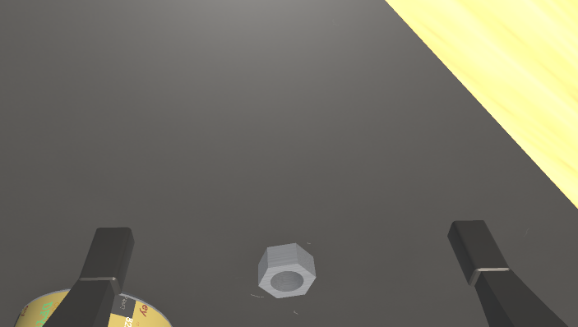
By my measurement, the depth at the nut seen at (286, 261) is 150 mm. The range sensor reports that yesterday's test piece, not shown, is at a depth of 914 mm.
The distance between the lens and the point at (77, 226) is 144 mm.
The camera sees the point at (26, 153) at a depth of 125 mm.
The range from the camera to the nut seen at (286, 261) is 150 mm.
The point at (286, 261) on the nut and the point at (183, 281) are 42 mm apart.
